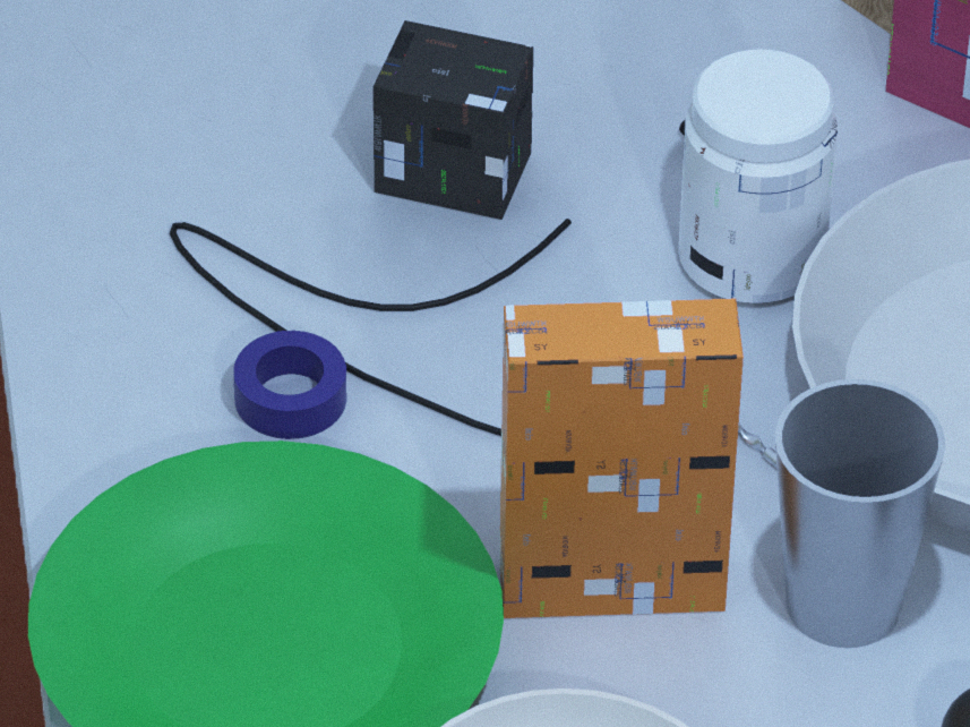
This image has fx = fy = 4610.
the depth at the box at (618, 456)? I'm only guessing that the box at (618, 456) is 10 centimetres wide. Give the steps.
Actual size ≈ 10.2 cm
Edges: (502, 456), (735, 460)
Apparent size = √((735 − 502)² + (460 − 456)²) = 233 px
Depth = focal length × actual size / apparent size = 4610 × 10.2 / 233 = 201.8 cm
